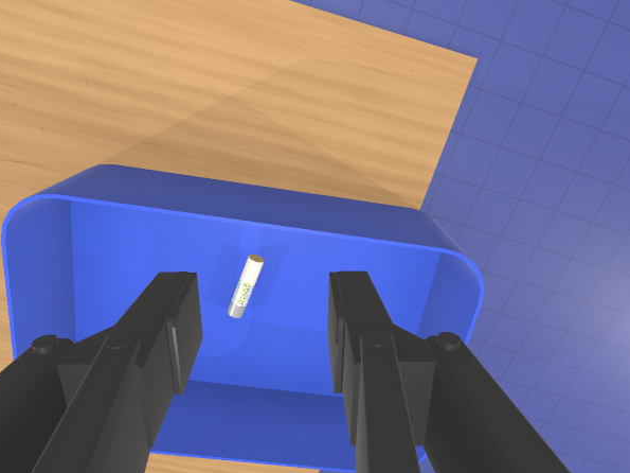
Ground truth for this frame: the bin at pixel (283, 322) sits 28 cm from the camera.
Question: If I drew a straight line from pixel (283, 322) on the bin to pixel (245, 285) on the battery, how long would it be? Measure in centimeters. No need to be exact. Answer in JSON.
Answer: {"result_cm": 4}

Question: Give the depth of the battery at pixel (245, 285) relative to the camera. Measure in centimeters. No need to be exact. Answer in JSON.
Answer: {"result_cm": 26}

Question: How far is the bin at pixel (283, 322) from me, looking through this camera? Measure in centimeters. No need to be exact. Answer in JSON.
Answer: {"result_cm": 28}

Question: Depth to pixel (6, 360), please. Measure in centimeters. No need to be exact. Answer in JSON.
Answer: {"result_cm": 29}

